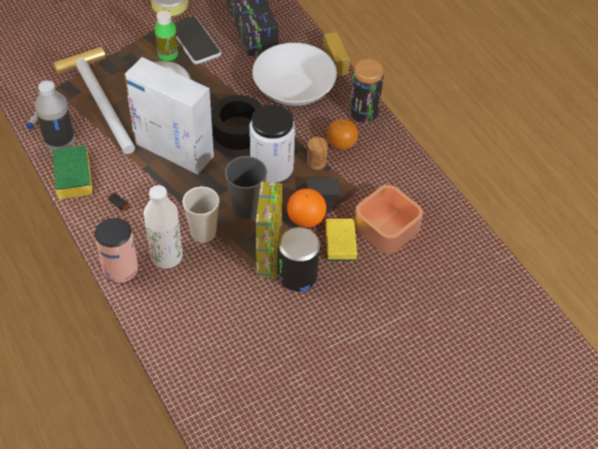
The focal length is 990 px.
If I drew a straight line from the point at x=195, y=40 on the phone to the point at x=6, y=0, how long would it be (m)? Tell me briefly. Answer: It comes to 0.47m.
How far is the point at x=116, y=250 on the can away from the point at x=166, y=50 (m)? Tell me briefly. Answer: Around 0.6m.
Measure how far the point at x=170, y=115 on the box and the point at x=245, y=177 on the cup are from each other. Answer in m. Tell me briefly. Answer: They're about 0.19m apart.
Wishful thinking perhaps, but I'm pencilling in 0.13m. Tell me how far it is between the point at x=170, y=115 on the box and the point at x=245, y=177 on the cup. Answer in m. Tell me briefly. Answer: About 0.19m apart.
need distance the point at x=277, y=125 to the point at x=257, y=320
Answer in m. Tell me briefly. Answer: That's roughly 0.38m.
